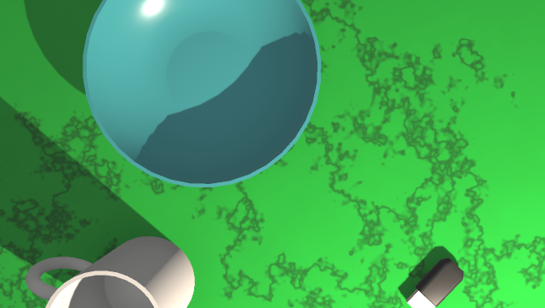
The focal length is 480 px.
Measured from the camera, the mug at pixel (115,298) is 44.5 centimeters away.
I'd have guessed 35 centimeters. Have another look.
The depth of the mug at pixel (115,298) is 44.5 centimeters.
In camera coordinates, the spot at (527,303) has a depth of 44 centimeters.
